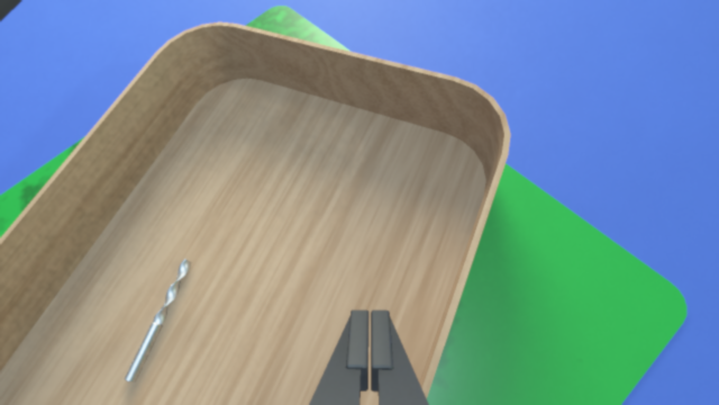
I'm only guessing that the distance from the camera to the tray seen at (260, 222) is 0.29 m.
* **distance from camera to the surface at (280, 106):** 0.25 m.
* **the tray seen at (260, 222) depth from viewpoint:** 0.215 m.
